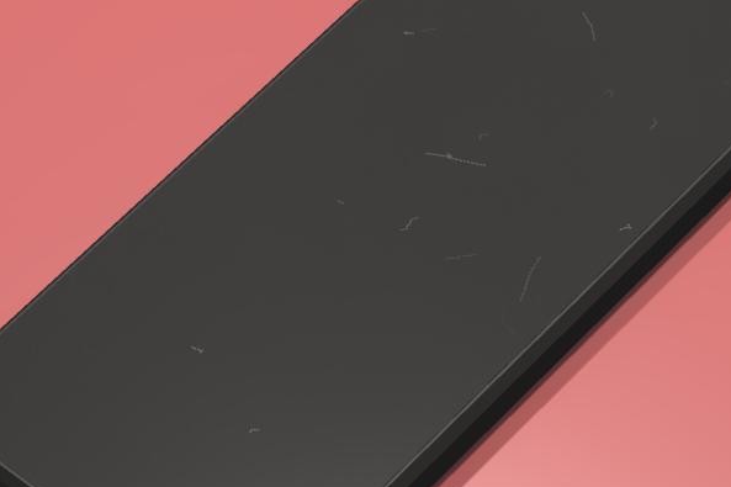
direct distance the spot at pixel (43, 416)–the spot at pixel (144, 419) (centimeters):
1.6
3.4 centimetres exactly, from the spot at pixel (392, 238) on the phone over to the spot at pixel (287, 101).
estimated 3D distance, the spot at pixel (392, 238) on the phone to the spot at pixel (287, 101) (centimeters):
3.4
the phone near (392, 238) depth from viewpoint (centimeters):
69.3
